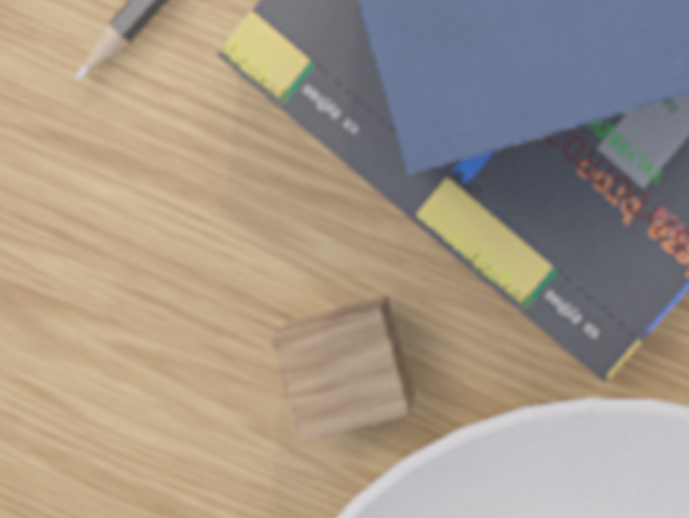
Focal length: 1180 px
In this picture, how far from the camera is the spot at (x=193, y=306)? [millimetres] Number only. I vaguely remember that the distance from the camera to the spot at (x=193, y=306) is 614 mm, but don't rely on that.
339

